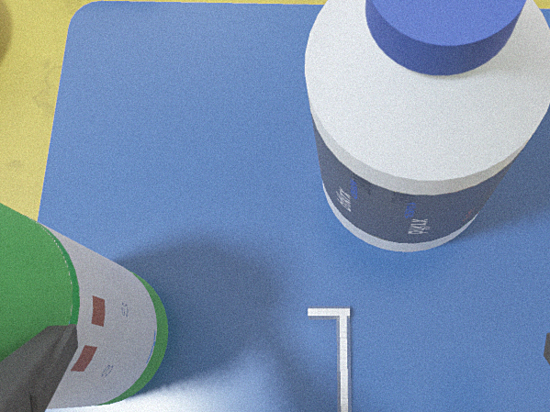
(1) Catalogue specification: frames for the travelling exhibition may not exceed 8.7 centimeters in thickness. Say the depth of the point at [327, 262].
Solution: 24.8 centimeters
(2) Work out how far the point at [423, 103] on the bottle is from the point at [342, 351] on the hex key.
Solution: 11.2 centimeters
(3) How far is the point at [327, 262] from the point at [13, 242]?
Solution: 12.4 centimeters
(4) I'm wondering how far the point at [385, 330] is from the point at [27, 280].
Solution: 13 centimeters
